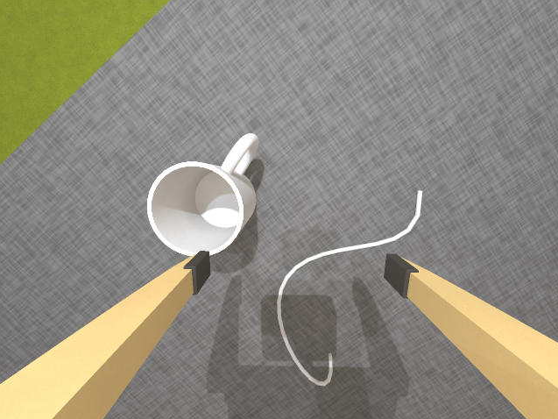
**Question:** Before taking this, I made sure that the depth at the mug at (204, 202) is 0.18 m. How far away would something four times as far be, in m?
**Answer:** 0.72

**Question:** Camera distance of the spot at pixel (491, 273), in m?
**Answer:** 0.194

